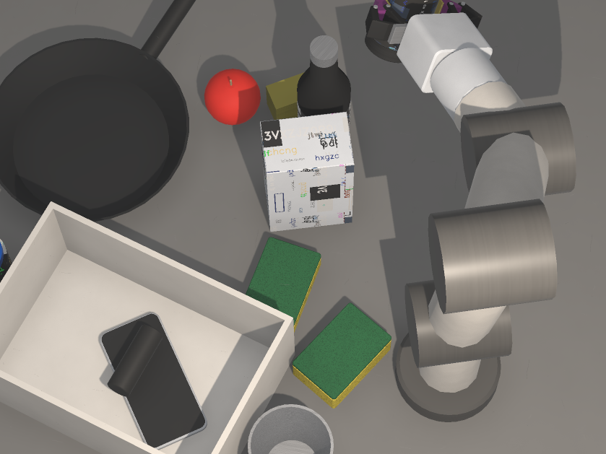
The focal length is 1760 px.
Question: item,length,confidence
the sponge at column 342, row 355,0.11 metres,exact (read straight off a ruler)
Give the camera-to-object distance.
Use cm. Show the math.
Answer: Actual span ≈ 11.0 cm (your figure)
Opposite edges: (310, 388), (373, 321)
Span in the image = √((373 − 310)² + (388 − 321)²) = 92 px
Distance = focal length × actual span / span in the image = 1760 × 11.0 / 92 = 210.4 cm
